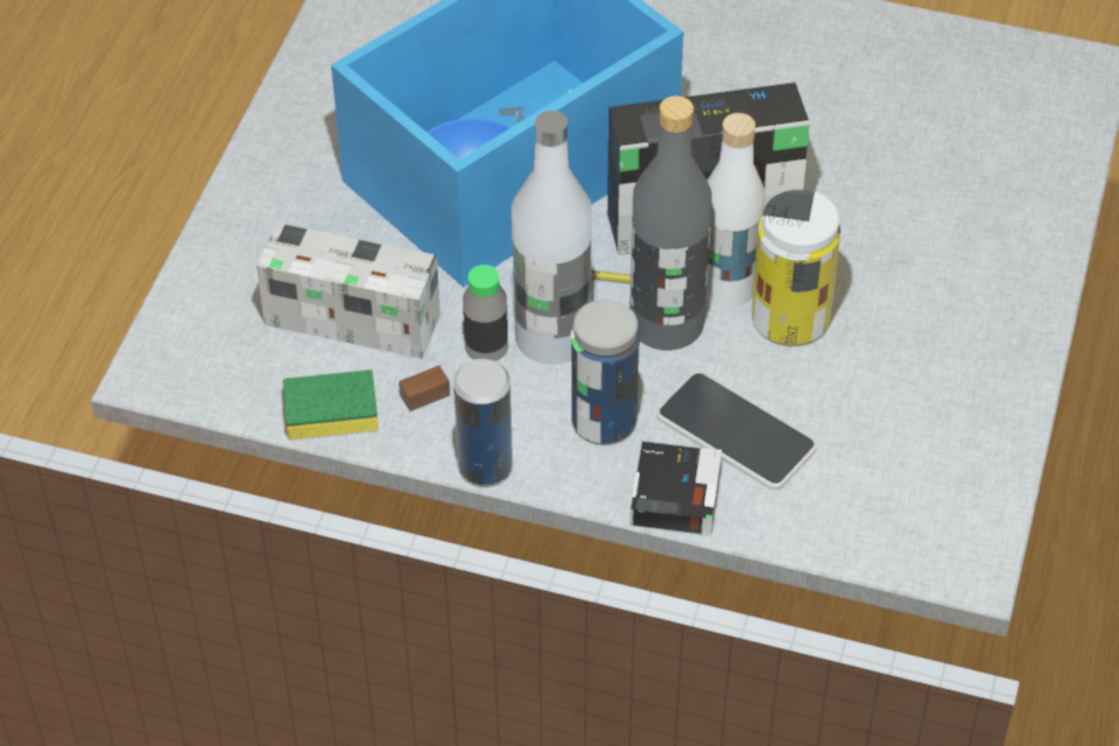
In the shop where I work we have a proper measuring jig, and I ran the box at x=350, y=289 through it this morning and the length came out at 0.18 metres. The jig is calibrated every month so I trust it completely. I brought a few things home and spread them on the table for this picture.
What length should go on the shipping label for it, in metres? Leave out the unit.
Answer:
0.18
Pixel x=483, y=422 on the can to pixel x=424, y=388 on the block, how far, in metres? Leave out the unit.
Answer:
0.14
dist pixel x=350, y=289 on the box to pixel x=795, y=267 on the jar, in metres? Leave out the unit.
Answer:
0.43
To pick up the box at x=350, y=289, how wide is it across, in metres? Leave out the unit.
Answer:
0.1
